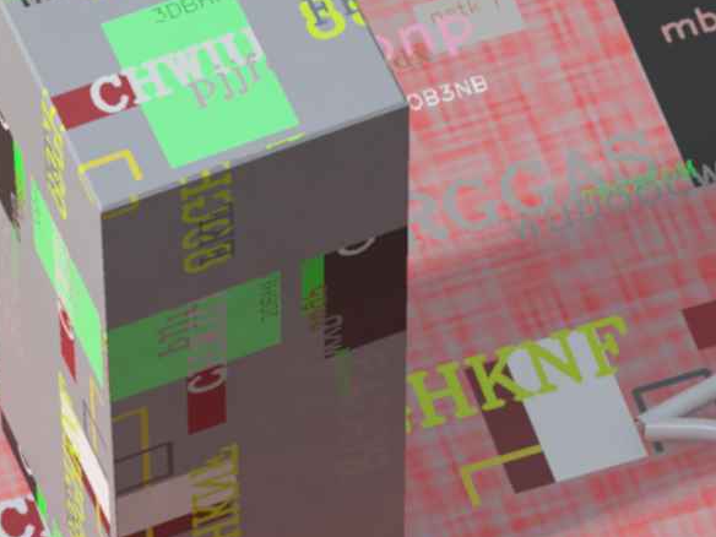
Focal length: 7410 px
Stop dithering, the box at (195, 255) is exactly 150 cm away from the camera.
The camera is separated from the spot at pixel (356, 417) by 158 cm.
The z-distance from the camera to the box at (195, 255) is 150 cm.
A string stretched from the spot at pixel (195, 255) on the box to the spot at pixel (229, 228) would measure 1 cm.
